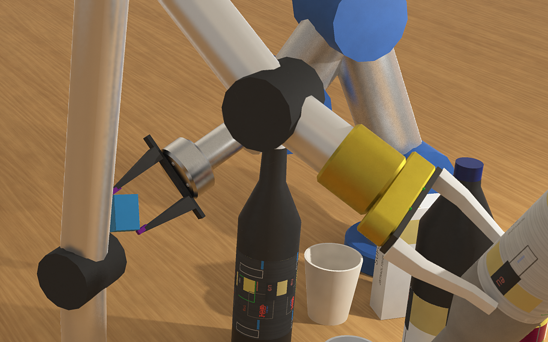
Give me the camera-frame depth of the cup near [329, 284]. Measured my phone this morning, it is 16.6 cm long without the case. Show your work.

True span ~ 6.6 cm
Edge pixels: (306, 284), (356, 284)
Apparent span = 356 - 306 = 50 px
Focal length ~ 950 px
Depth = focal length * true span / apparent span = 950 * 6.6 / 50 = 125.4 cm
